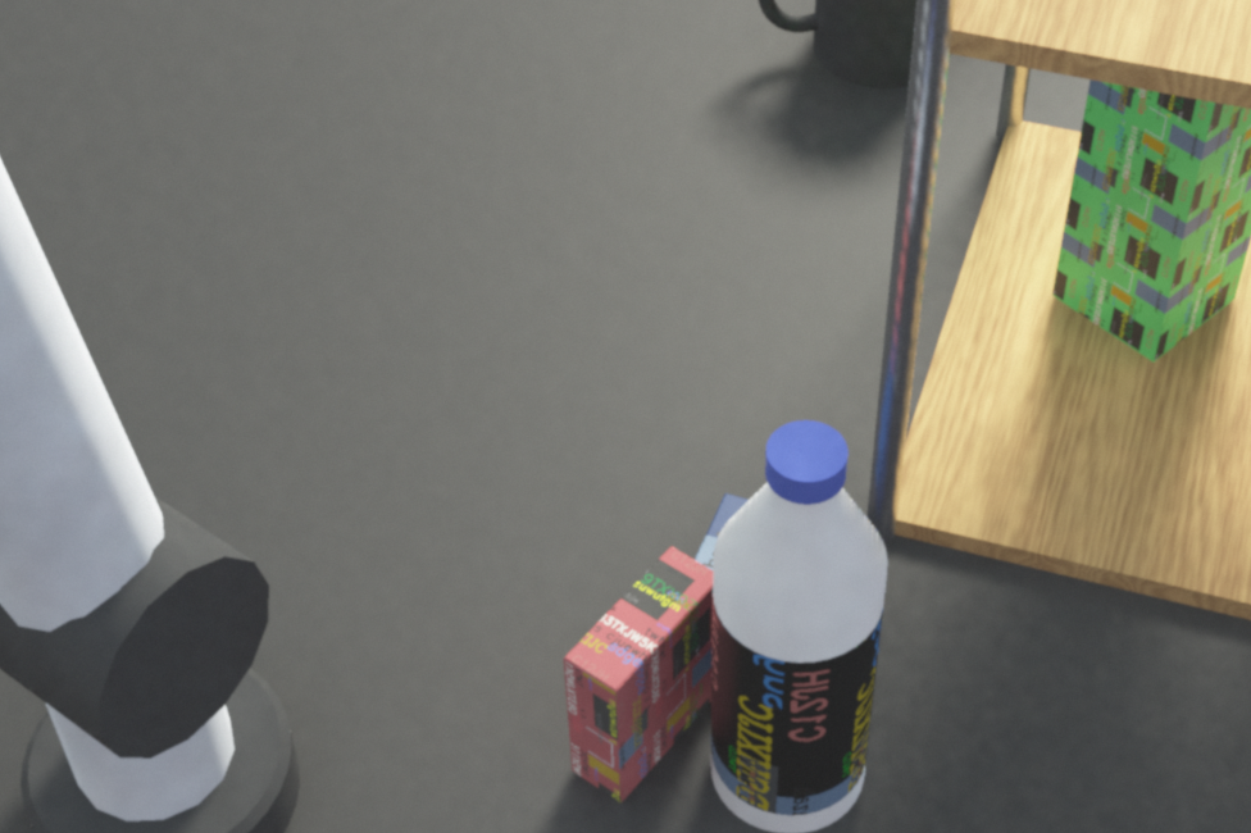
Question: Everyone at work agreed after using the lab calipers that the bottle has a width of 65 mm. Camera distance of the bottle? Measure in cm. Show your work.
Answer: Physical size = 6.5 cm (given)
Edges: (713, 626), (880, 628)
Size in the image = sqrt((880 - 713)^2 + (628 - 626)^2) = 167 px
Focal length ≈ 2070 px
Distance from the camera = focal length * physical size / size in the image = 2070 * 6.5 / 167 = 80.6 cm
